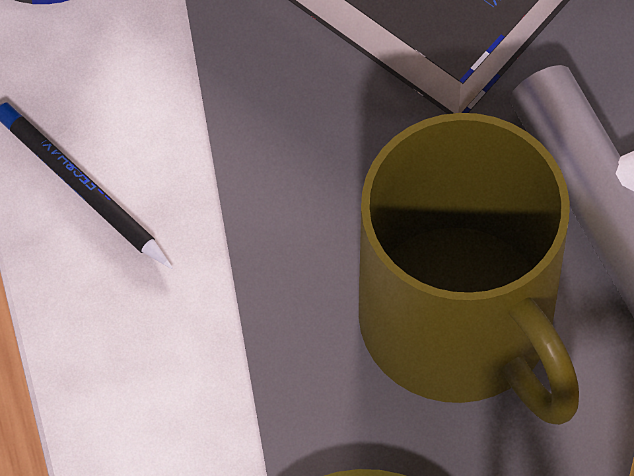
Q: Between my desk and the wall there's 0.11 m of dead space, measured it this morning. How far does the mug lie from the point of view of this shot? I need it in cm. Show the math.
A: Physical size ≈ 7.7 cm
Endpoints: (359, 276), (561, 266)
Size in the image = sqrt((561 - 359)^2 + (276 - 266)^2) = 202 px
Focal length ≈ 3300 px
Depth = focal length * physical size / size in the image = 3300 * 7.7 / 202 = 125.8 cm
